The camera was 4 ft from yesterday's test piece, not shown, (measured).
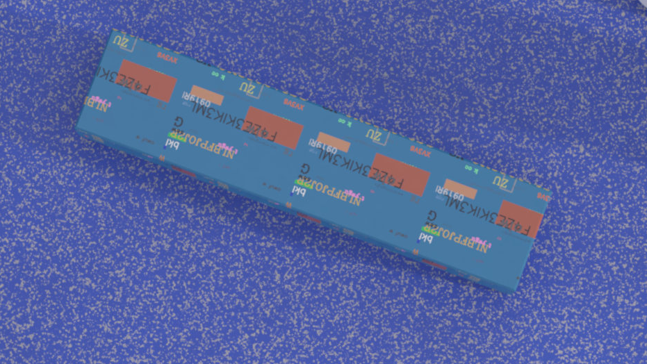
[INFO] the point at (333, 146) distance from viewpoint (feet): 5
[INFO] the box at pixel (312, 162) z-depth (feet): 5
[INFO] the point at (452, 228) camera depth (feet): 5
